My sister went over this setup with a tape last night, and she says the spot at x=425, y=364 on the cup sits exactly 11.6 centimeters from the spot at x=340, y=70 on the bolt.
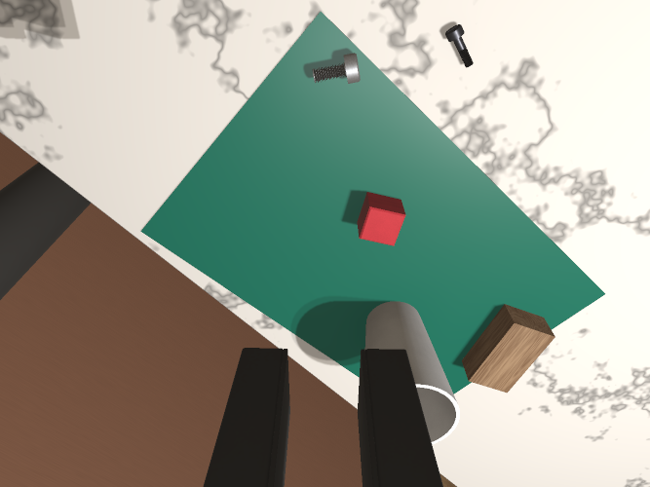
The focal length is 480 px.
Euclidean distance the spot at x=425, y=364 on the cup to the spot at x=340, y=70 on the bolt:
11.6 centimeters
